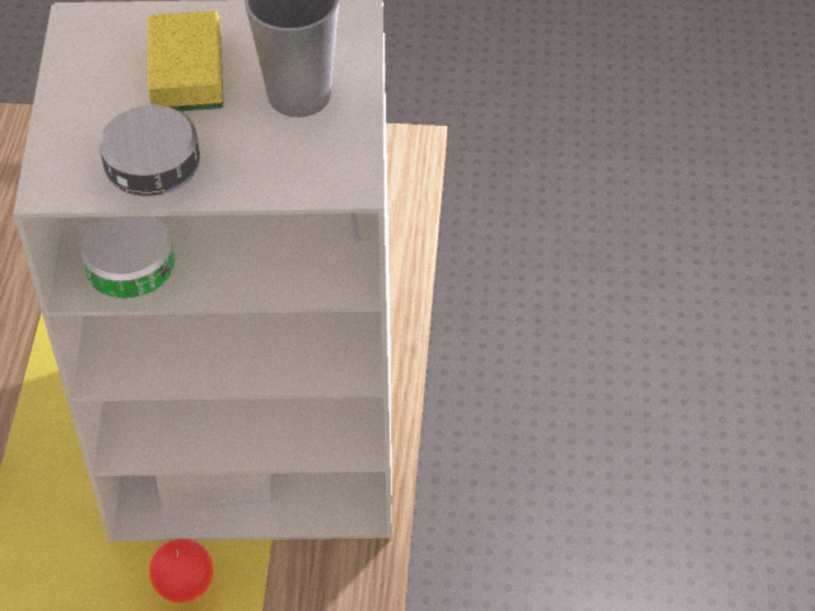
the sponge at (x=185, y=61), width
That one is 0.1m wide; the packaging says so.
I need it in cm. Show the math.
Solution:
Physical size ≈ 10.0 cm (from the question)
There's nothing to calculate: the width is 10.0 cm.
